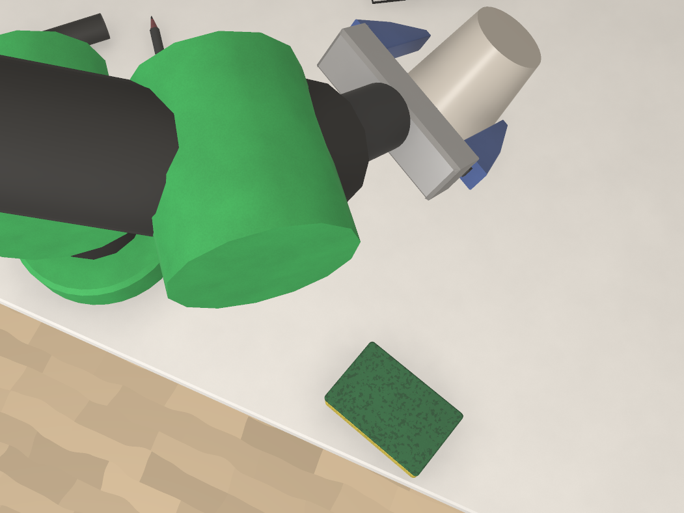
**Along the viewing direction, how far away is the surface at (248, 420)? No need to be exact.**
roughly 148cm

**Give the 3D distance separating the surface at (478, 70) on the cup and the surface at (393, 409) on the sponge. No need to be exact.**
roughly 27cm

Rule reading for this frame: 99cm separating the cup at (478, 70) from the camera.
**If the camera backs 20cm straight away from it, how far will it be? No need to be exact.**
119cm

